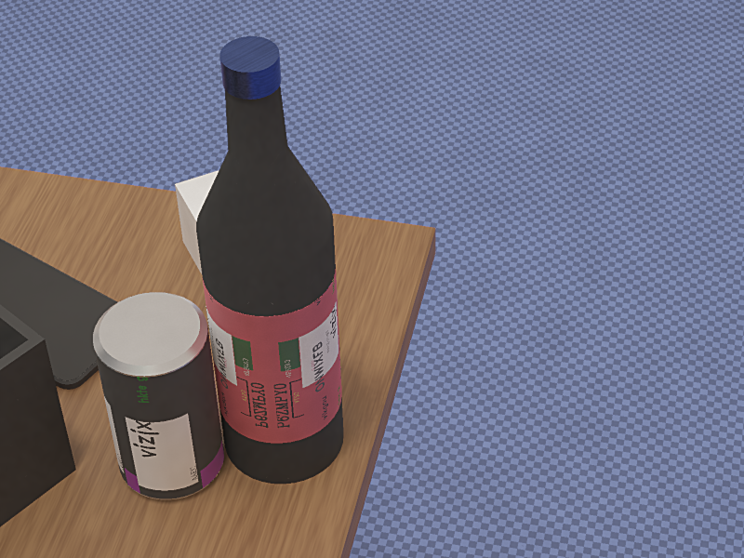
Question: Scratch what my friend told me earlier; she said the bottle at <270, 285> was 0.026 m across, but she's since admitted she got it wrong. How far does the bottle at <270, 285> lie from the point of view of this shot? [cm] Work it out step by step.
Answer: Physical size ~ 7.4 cm
Endpoints: (201, 263), (334, 256)
Size in pixels = sqrt((334 - 201)**2 + (263 - 256)**2) = 133 px
Focal length ~ 1590 px
Distance = focal length * physical size / size in pixels = 1590 * 7.4 / 133 = 88.5 cm
